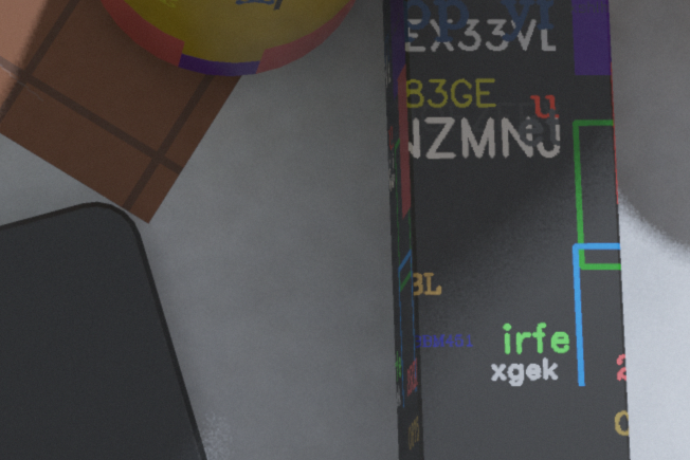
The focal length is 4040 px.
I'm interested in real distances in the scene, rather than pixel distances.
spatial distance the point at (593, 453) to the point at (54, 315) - 0.125m.
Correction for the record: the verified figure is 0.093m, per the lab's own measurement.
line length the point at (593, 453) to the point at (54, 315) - 0.093m.
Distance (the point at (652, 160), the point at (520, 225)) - 0.044m.
